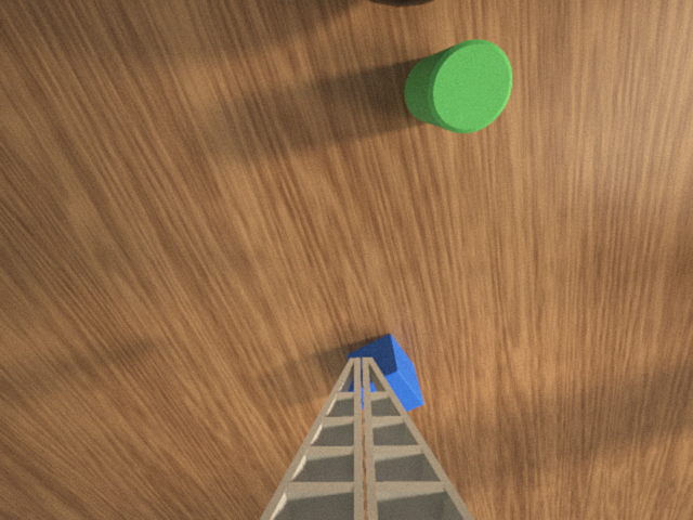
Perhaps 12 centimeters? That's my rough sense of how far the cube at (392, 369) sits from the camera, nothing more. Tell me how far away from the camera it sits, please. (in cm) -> Approximately 16.6 cm.
